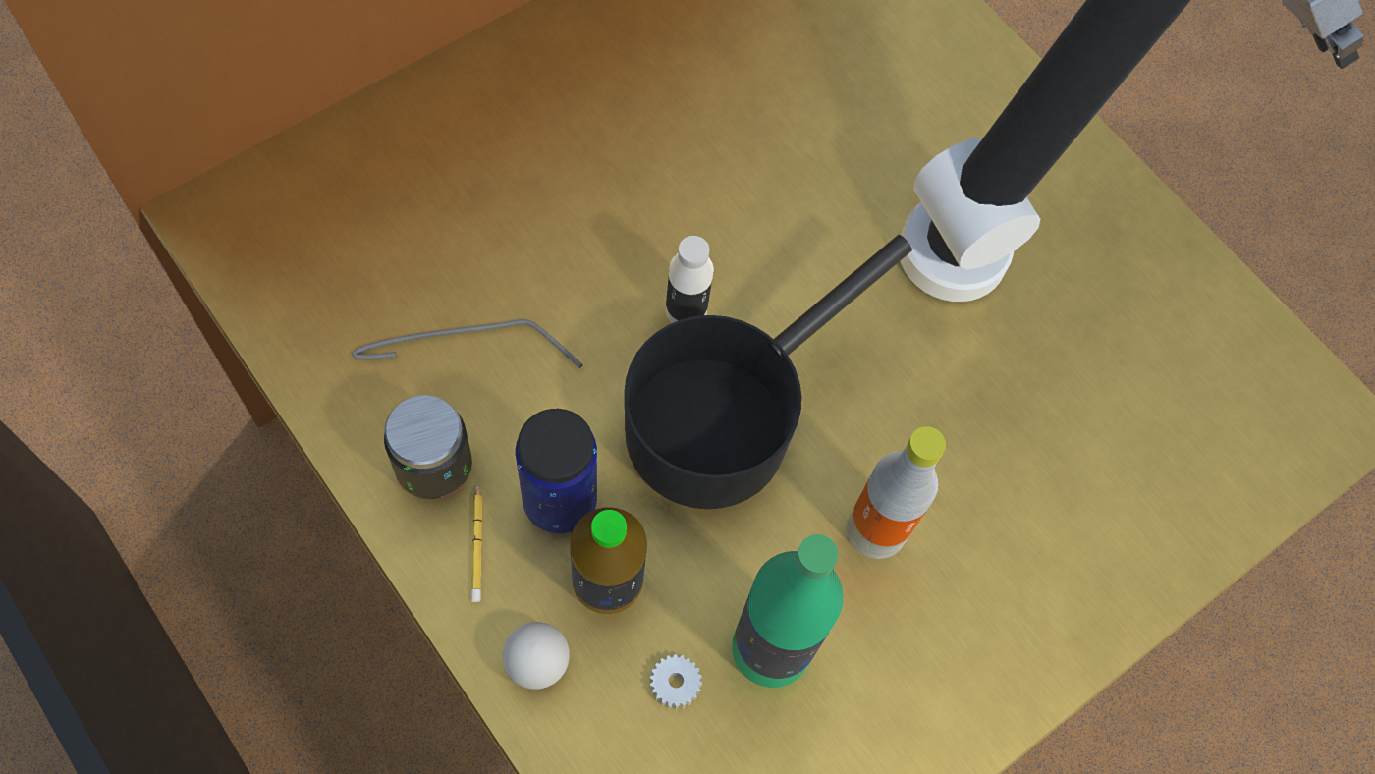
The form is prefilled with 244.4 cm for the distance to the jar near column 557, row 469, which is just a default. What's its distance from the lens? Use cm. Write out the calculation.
Real span ~ 7.0 cm
Edge pixels: (518, 470), (596, 470)
Span in the image = 596 - 518 = 78 px
Focal length ~ 1360 px
Depth = focal length * real span / span in the image = 1360 * 7.0 / 78 = 122.1 cm
